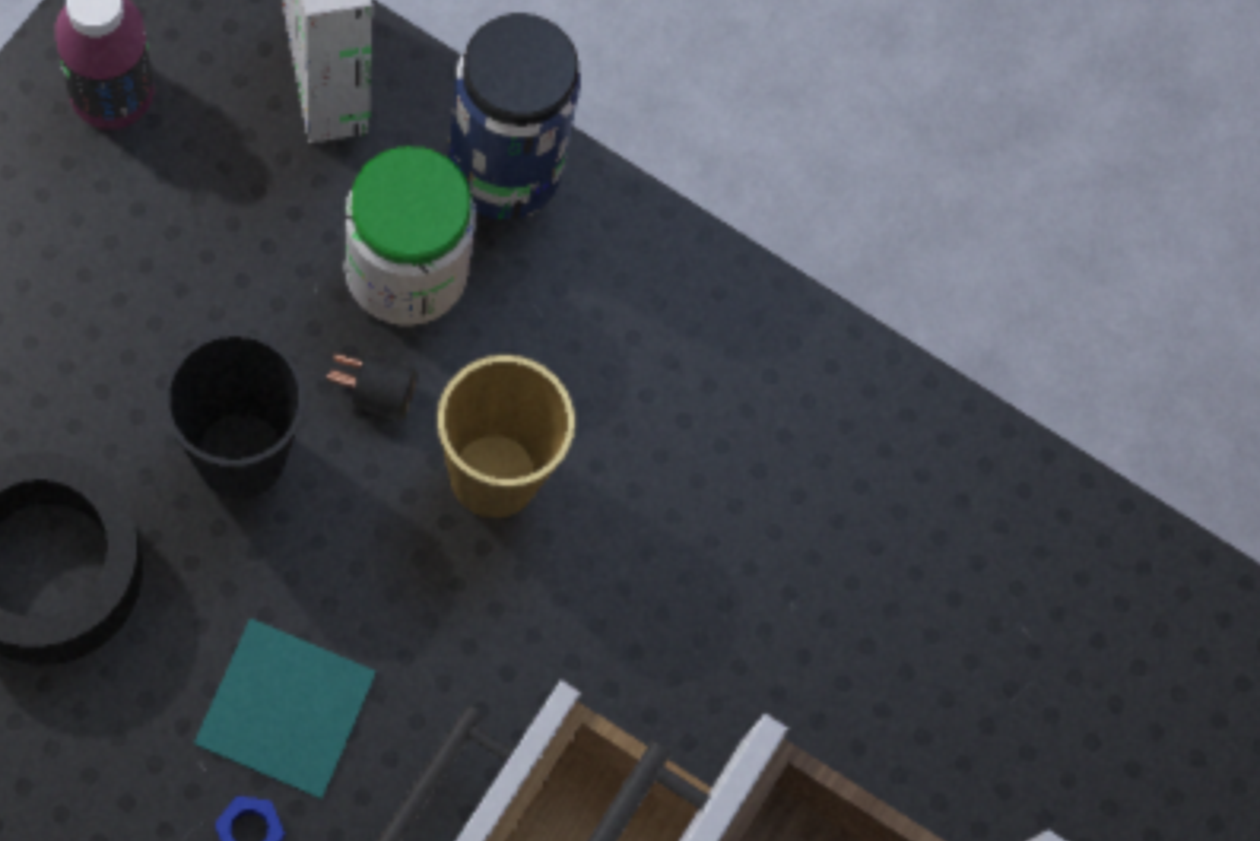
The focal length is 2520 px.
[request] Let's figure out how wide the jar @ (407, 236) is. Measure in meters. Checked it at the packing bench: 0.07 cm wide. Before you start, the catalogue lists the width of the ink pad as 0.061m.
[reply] About 0.07m, going by the photo. Is 0.07 cm a typo?
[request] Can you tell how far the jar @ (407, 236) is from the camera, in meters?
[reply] ~1.35m
